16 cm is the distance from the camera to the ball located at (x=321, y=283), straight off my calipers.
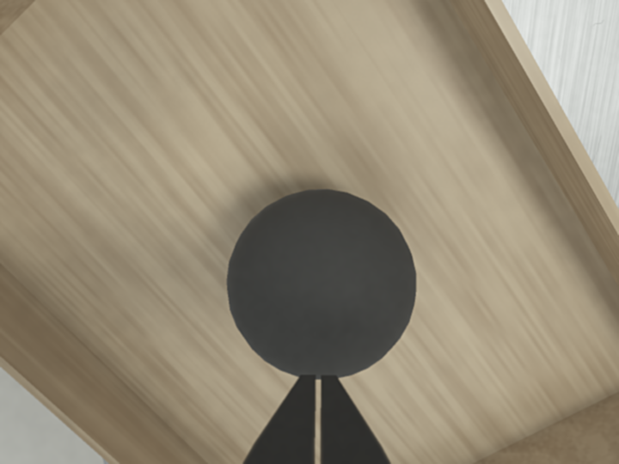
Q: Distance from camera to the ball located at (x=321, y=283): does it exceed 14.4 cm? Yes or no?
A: Yes.
